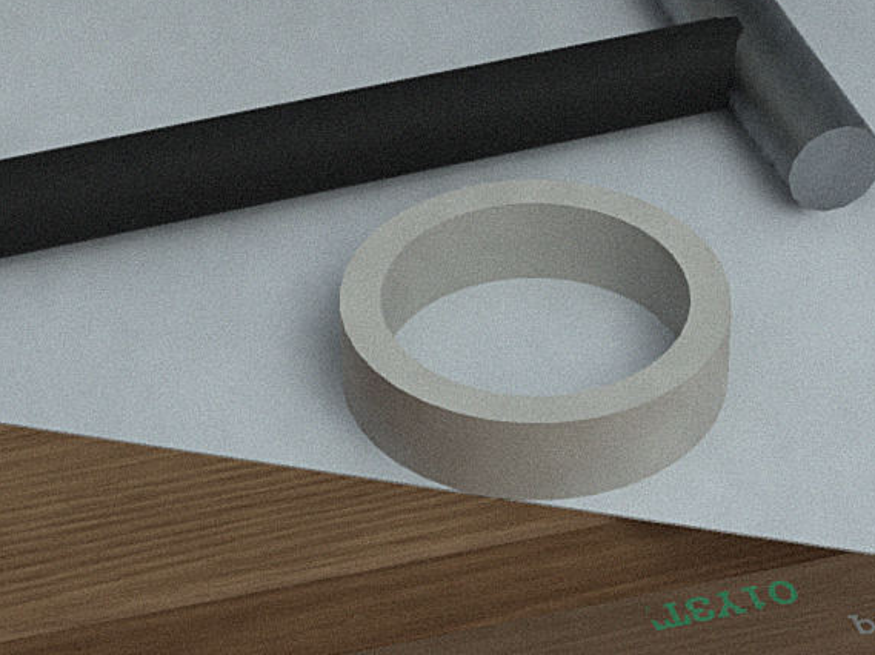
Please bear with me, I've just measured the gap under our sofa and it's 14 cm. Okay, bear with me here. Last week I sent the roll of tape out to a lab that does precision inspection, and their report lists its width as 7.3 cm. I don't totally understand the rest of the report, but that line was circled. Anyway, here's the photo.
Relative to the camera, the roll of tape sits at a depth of 68.9 cm.
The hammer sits 76.6 cm from the camera.
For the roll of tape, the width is 7.3 cm.
